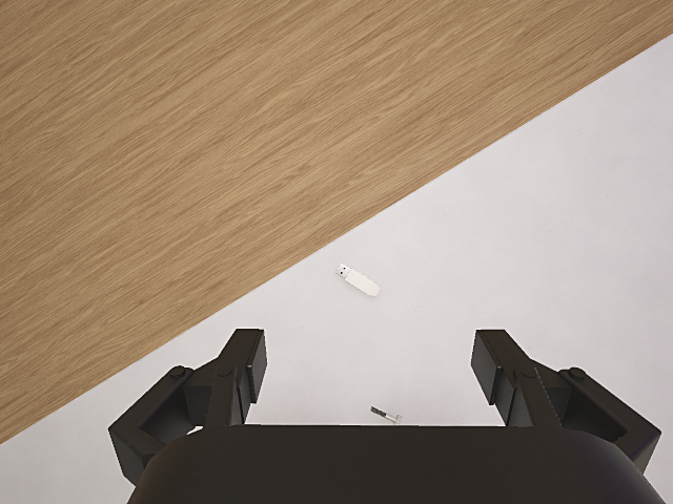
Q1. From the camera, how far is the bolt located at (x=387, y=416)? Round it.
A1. The bolt located at (x=387, y=416) is at a depth of 36 cm.

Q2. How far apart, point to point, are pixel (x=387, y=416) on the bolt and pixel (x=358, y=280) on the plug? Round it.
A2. A straight line from pixel (x=387, y=416) on the bolt to pixel (x=358, y=280) on the plug would be 13 cm long.

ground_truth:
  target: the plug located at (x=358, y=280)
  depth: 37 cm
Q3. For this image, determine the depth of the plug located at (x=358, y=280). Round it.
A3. The plug located at (x=358, y=280) sits 37 cm from the camera.

